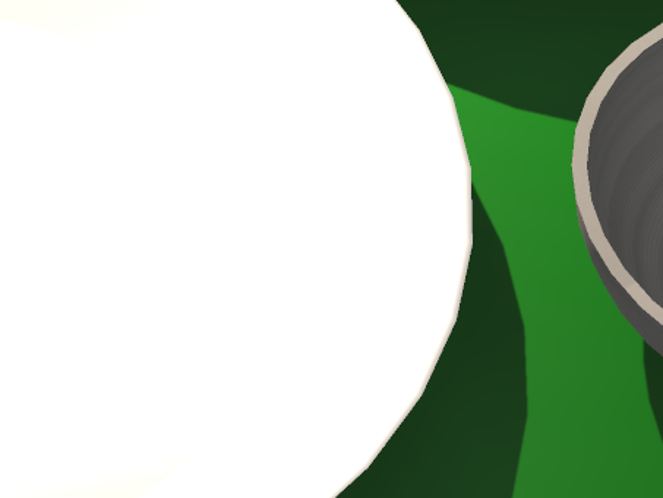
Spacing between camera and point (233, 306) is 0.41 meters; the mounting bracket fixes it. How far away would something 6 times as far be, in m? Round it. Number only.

2.46

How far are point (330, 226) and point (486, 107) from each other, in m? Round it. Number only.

0.04

